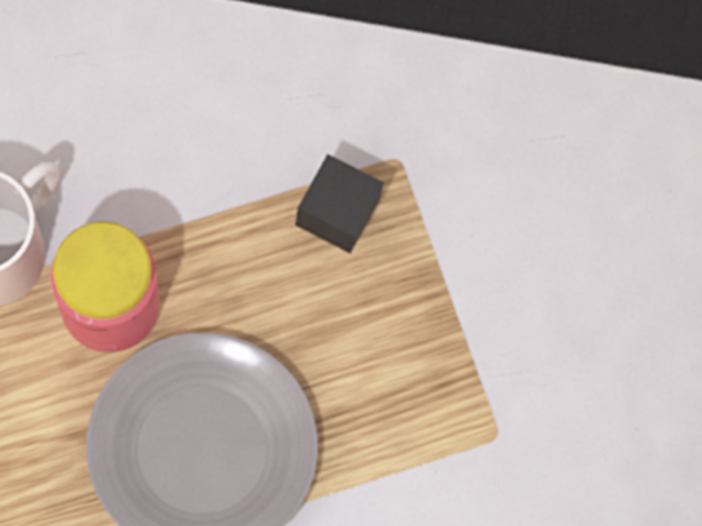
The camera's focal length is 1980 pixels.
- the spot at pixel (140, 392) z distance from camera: 4.9 ft
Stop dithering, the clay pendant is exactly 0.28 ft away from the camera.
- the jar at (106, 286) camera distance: 4.6 ft
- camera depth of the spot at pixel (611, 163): 5.2 ft
